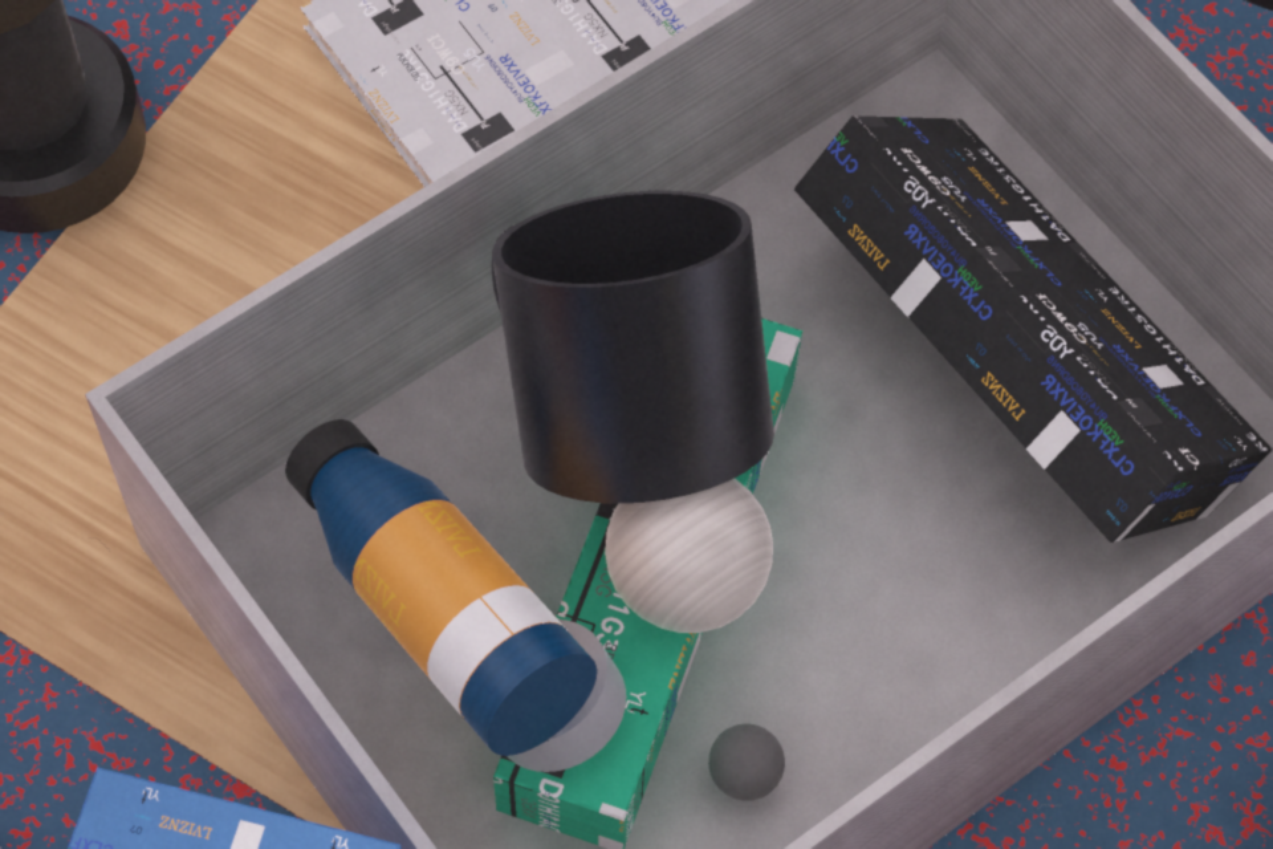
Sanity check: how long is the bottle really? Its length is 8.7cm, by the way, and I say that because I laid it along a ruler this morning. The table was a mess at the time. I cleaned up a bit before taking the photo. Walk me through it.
Actual size ≈ 8.7 cm (from the question)
No estimate is needed, so the answer is 8.7 cm.
